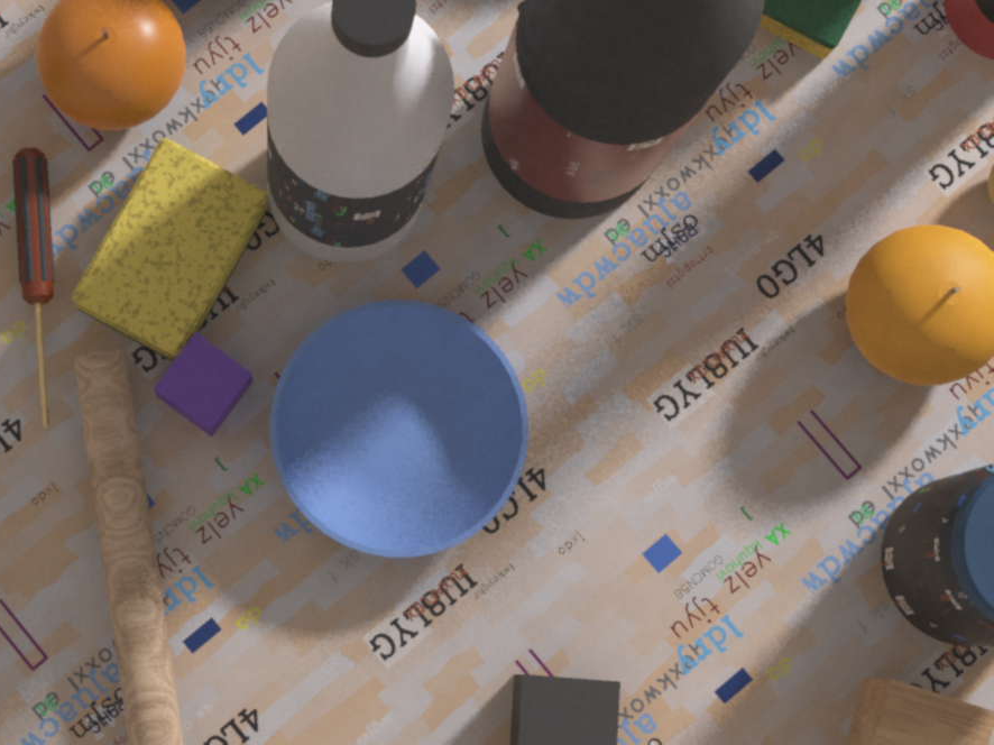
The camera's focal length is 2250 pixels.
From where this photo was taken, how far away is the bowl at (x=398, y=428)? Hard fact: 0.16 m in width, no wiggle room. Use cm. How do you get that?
True span = 16.0 cm (as stated)
Opposite edges: (270, 428), (527, 428)
Span in the image = 527 - 270 = 257 px
Distance = focal length · true span / span in the image = 2250 · 16.0 / 257 = 140.1 cm
